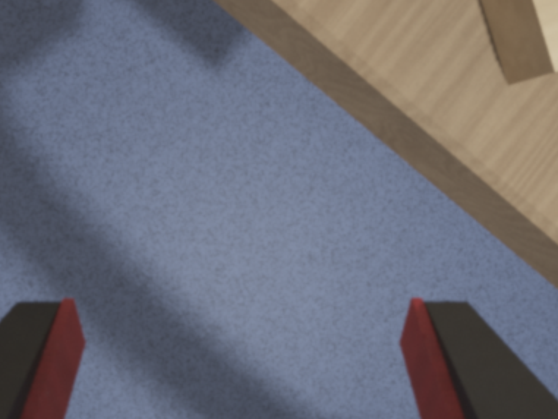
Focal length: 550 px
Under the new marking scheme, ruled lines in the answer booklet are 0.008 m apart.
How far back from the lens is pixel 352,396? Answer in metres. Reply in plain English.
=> About 1.047 m from the camera.
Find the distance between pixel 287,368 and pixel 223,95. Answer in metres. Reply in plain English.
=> I get 0.515 m.
